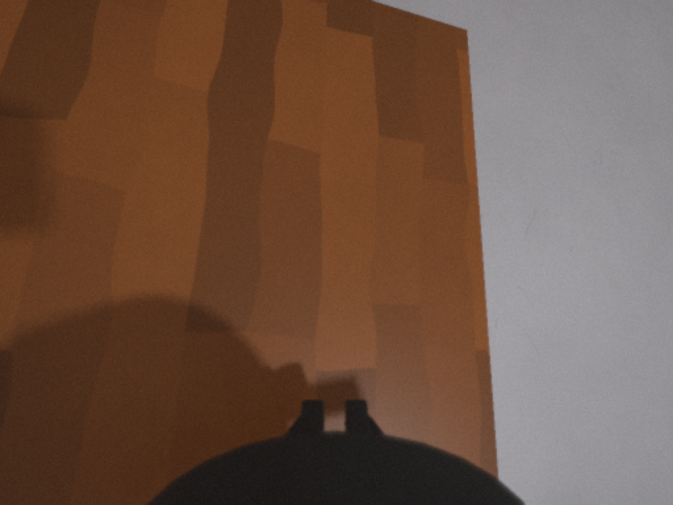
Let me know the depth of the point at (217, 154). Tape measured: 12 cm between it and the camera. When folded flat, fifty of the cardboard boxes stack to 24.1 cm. 12 cm.
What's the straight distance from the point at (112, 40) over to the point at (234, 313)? Roughly 8.7 cm.
